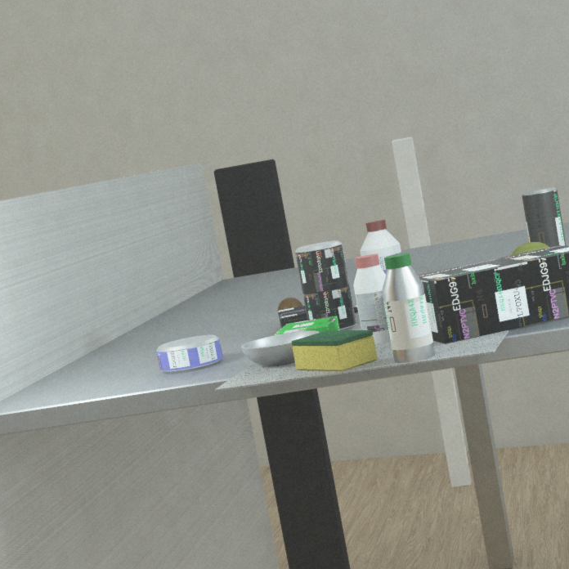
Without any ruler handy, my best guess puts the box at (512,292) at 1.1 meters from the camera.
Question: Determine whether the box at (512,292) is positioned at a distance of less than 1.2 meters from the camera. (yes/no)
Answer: no

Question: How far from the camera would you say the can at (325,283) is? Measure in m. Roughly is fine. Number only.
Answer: 2

